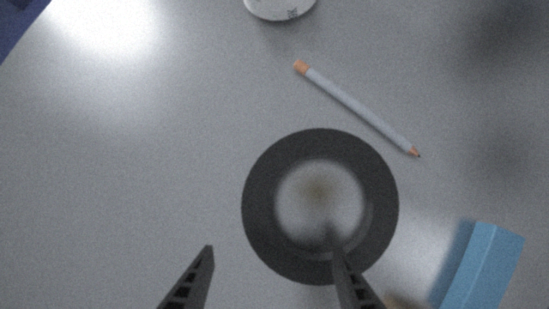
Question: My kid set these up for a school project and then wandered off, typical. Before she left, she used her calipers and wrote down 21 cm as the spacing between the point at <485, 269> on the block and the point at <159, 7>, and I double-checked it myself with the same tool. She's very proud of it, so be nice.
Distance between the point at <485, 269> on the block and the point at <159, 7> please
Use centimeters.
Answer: 21 cm

